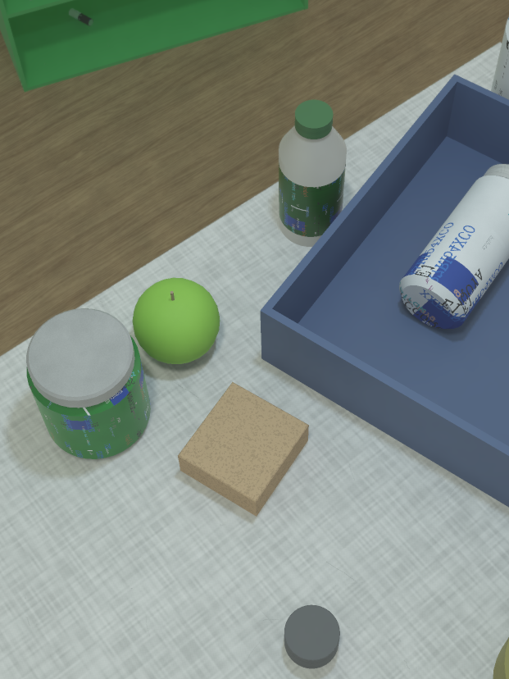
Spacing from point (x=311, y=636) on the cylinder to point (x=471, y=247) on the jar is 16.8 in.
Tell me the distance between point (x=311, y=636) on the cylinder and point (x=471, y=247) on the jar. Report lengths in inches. 16.8 in
